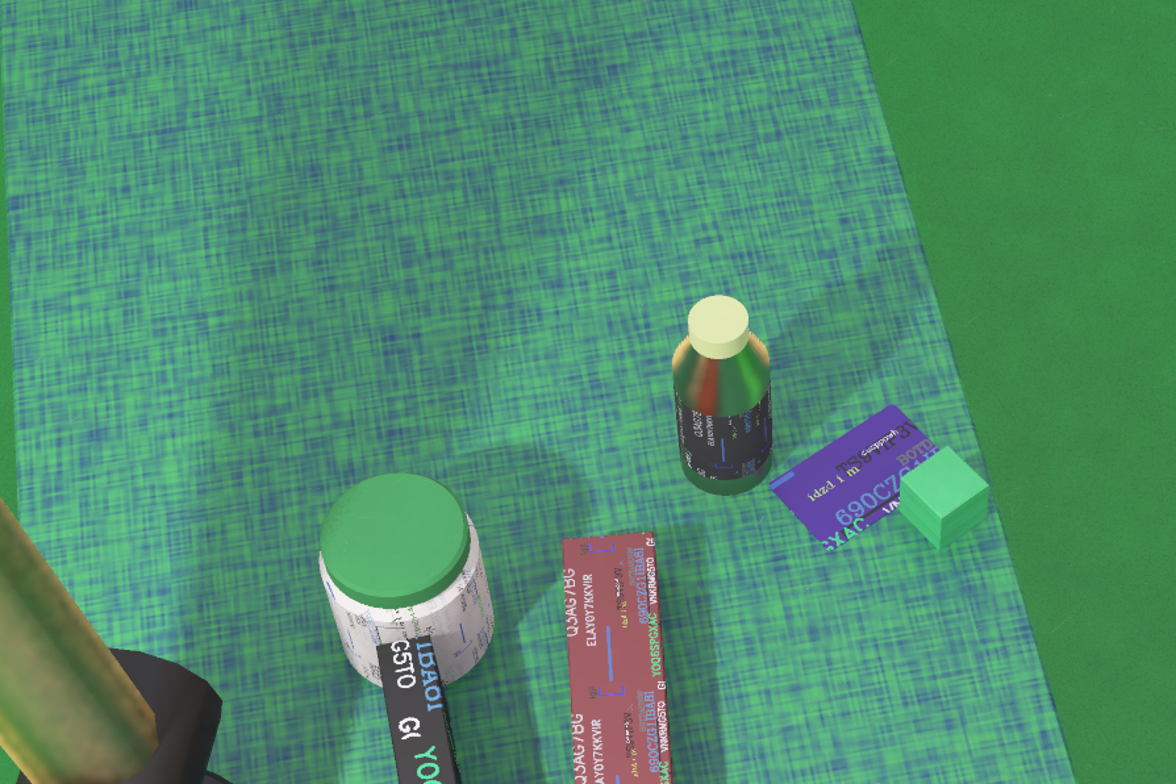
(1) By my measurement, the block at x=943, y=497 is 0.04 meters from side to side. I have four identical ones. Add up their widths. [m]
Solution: 0.16 meters
